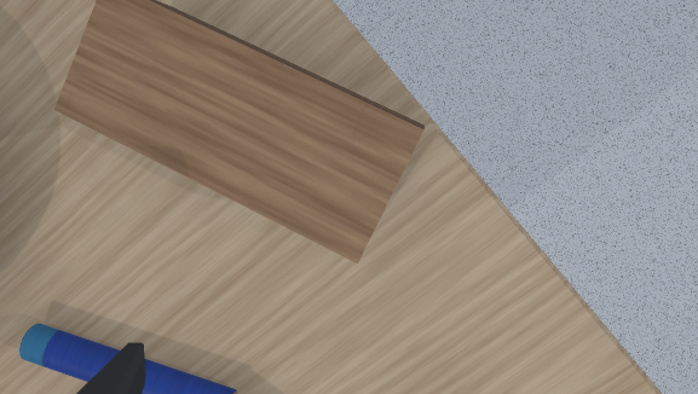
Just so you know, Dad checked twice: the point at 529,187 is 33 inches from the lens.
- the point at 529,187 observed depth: 33 inches
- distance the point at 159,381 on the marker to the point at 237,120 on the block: 5 inches
